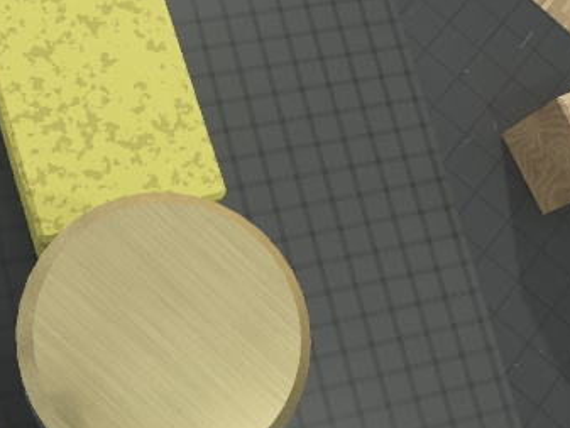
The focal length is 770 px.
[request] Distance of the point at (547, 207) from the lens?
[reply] approximately 35.5 centimeters
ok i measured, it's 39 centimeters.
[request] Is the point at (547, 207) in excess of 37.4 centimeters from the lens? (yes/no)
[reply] yes
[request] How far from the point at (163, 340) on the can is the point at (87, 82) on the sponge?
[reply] approximately 13.6 centimeters
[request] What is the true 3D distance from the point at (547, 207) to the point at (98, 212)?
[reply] approximately 25.1 centimeters
